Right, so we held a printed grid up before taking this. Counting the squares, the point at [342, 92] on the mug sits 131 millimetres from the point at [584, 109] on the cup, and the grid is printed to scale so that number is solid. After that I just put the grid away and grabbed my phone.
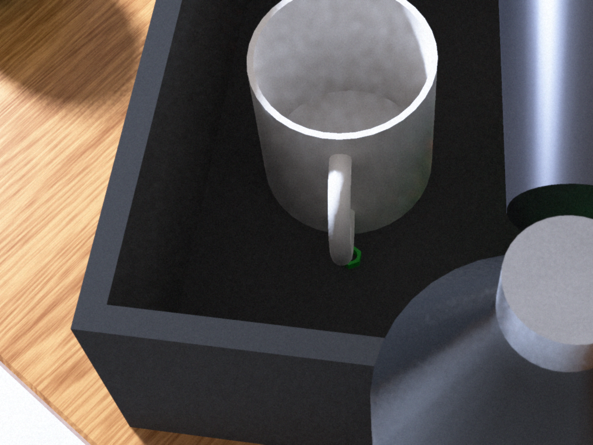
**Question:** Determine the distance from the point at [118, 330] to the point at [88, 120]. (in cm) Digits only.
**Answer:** 16.2

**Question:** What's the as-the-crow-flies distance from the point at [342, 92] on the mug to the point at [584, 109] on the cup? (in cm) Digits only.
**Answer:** 13.1

